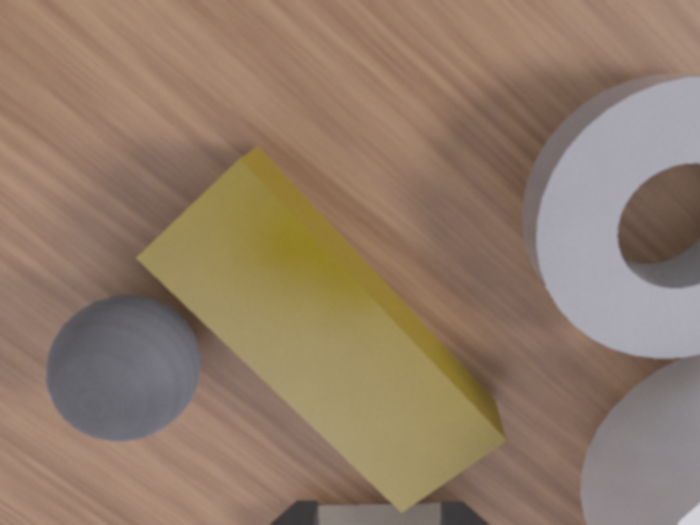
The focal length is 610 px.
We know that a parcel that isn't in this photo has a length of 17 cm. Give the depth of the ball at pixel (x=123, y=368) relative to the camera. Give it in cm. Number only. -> 15.3
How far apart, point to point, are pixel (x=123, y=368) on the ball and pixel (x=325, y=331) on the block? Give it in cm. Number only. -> 5.1
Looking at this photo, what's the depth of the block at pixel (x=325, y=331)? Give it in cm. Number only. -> 16.3
